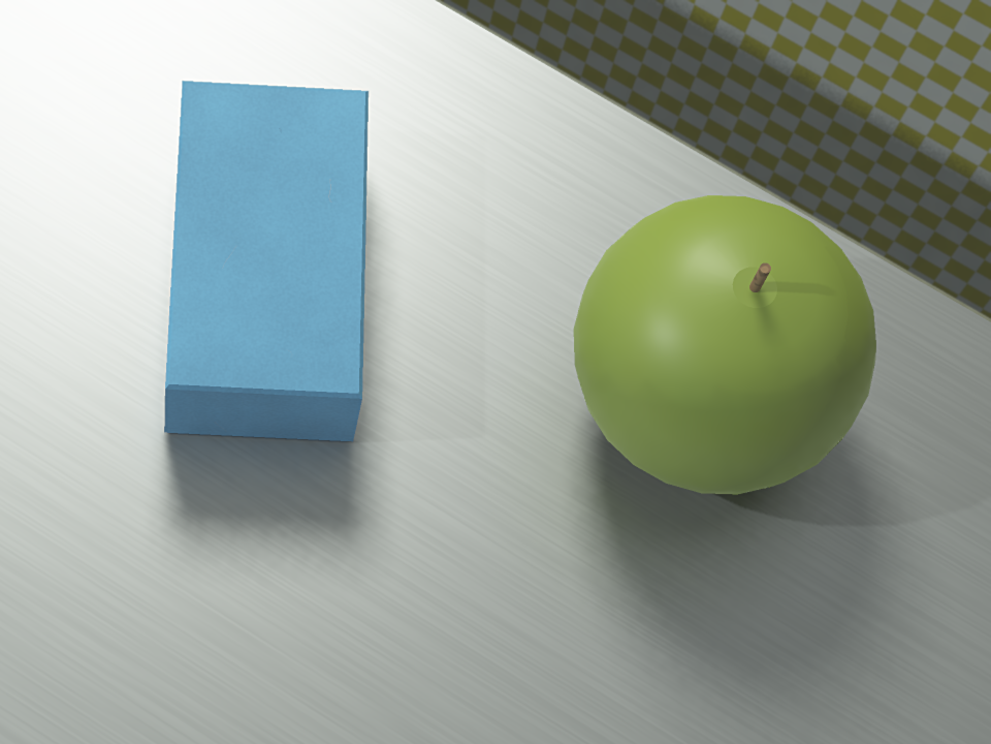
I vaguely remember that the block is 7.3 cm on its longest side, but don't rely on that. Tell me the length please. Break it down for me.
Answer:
Distance from the camera: about 58.7 cm
Edges: (261, 436), (278, 86)
Apparent size = sqrt((278 - 261)^2 + (436 - 86)^2) = 350 px
Focal length: about 2460 px
Real size = distance from the camera * apparent size / focal length = 58.7 * 350 / 2460 = 8.4 cm
